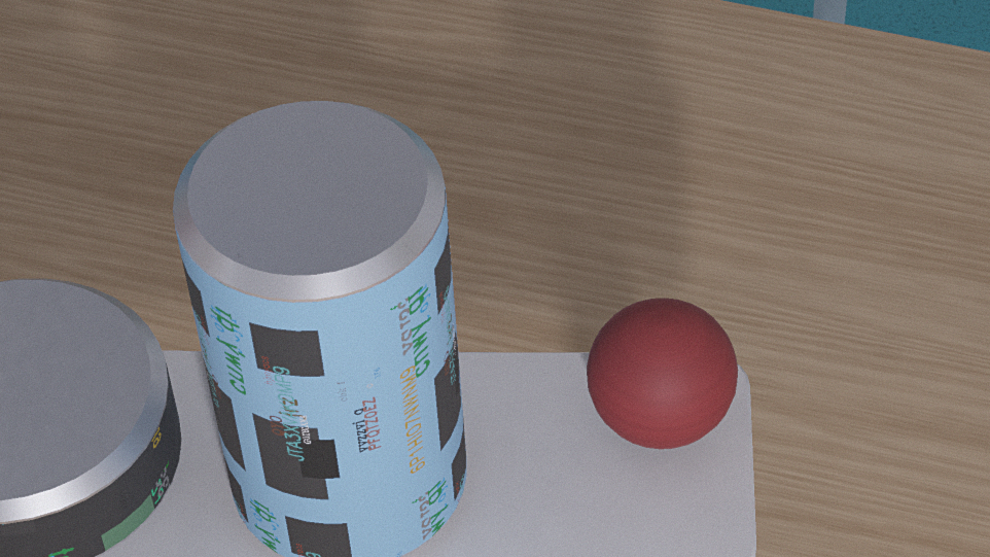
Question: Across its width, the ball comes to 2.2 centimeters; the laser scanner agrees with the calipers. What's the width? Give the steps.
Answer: True span ≈ 2.2 cm (as stated)
There's nothing to calculate: the width is 2.2 cm.
